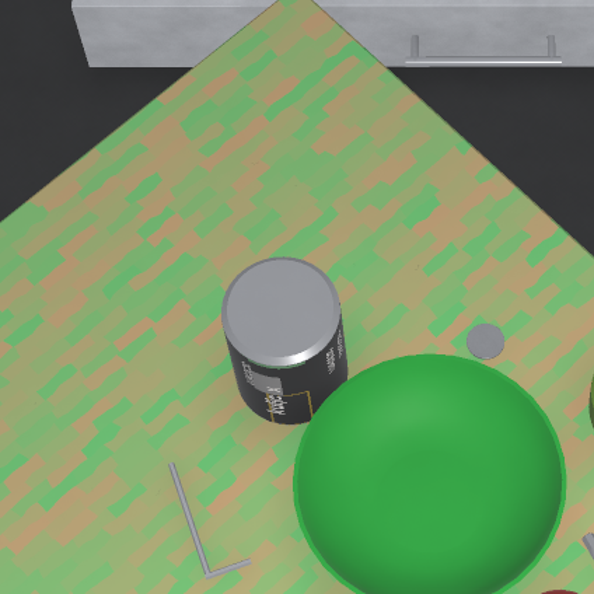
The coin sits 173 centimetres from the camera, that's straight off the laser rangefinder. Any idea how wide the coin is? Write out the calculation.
Distance from the camera ≈ 173.0 cm (given)
Endpoints: (467, 341), (503, 341)
Apparent span = 503 - 467 = 36 px
Focal length ≈ 2220 px
Actual span = distance from the camera * apparent span / focal length = 173.0 * 36 / 2220 = 2.8 cm
